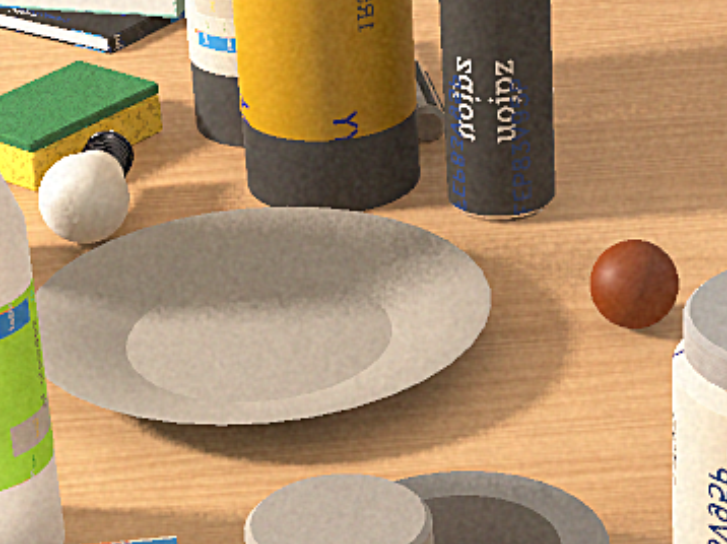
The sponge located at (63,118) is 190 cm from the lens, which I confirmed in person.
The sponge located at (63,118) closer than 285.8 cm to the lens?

yes

